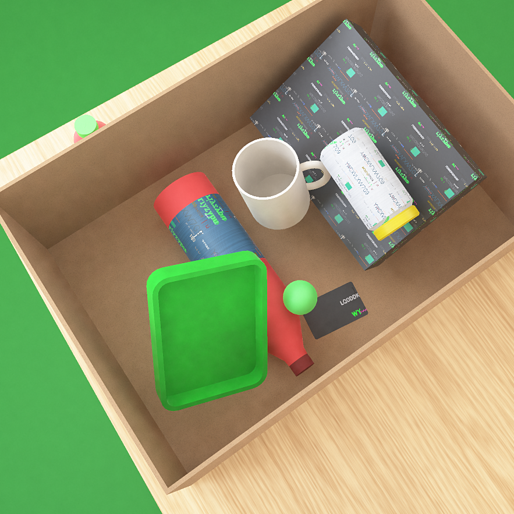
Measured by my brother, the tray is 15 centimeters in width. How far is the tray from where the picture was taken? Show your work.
Physical size = 15.0 cm (as stated)
Opposite edges: (150, 336), (266, 325)
Size in pixels = sqrt((266 - 150)^2 + (336 - 325)^2) = 117 px
Focal length: about 690 px
Depth = focal length * physical size / size in pixels = 690 * 15.0 / 117 = 88.5 cm
